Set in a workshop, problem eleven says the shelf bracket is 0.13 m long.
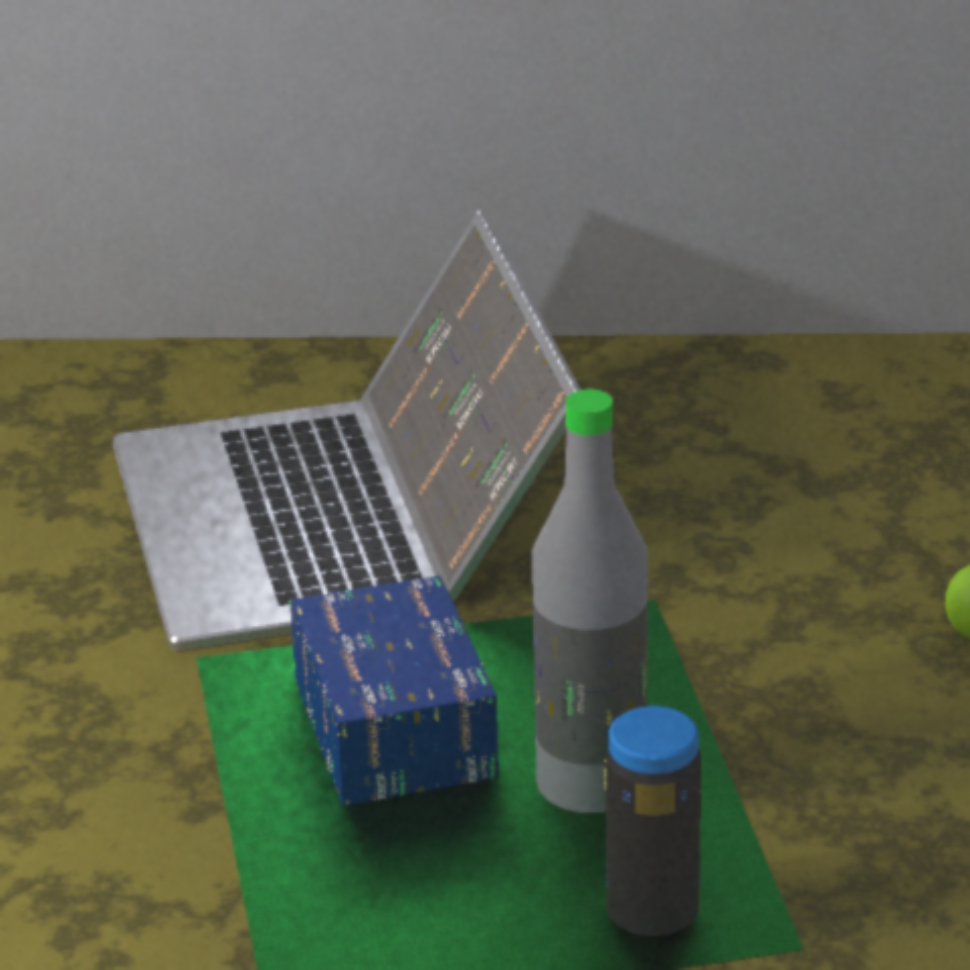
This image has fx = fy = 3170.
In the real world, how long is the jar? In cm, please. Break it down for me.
Depth ≈ 201.8 cm
Endpoints: (653, 708), (653, 936)
Span in pixels = 936 - 708 = 228 px
Real span = depth · span in pixels / focal length = 201.8 · 228 / 3170 = 14.5 cm
